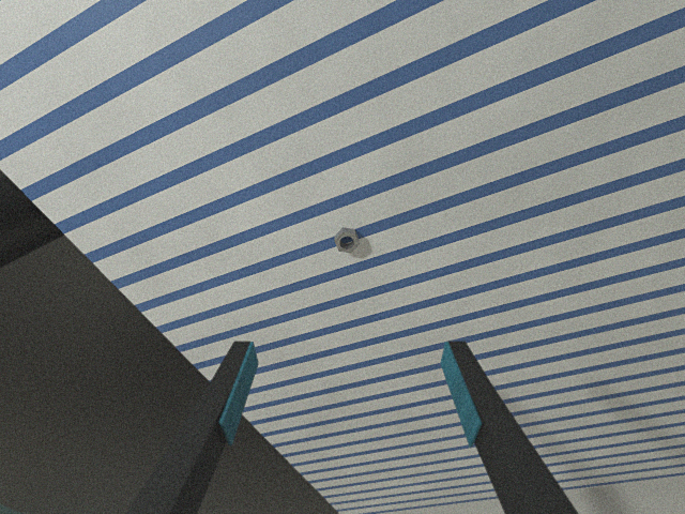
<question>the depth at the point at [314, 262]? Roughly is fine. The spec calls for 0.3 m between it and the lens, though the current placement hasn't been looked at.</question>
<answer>0.22 m</answer>
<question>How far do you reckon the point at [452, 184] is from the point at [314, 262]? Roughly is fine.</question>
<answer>0.12 m</answer>
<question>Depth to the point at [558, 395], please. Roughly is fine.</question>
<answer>0.3 m</answer>
